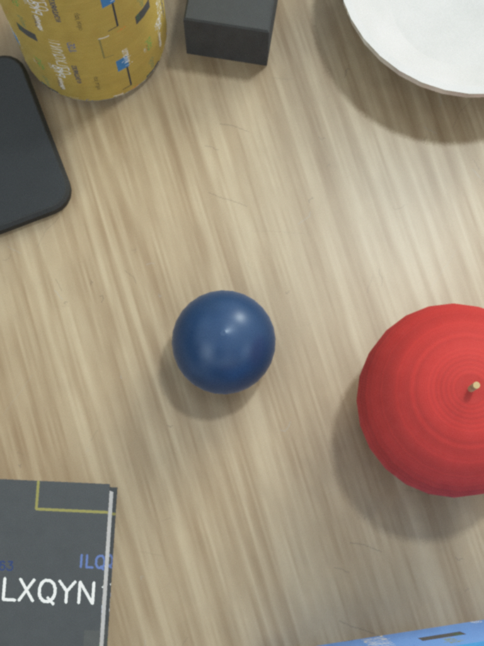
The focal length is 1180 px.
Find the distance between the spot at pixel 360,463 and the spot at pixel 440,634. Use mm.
80 millimeters
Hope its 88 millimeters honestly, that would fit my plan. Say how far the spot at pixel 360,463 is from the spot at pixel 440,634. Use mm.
80 millimeters
